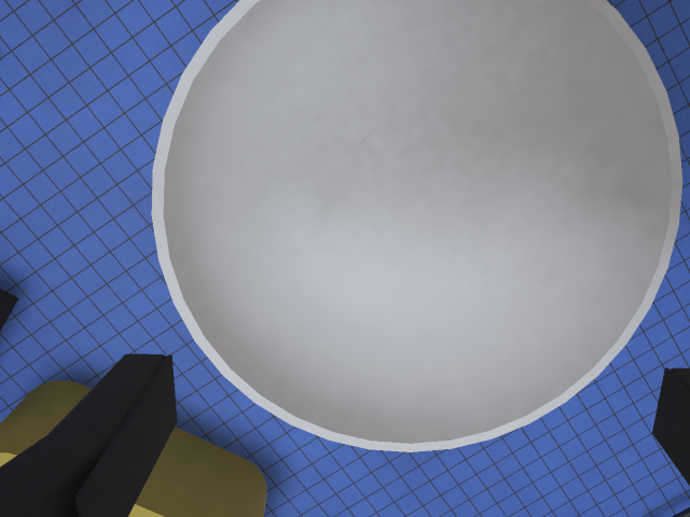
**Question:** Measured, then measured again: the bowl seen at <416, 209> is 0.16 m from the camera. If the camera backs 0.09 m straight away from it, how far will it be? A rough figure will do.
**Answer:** 0.25 m

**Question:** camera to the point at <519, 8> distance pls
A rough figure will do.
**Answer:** approximately 0.13 m

